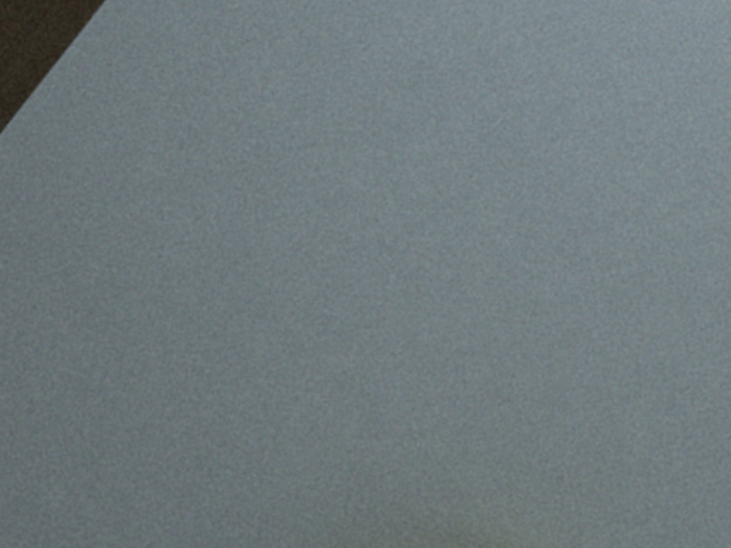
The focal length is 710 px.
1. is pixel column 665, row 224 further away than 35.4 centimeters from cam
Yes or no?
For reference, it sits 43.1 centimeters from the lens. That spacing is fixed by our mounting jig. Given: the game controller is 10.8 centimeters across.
Yes
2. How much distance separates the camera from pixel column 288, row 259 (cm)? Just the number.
45.3
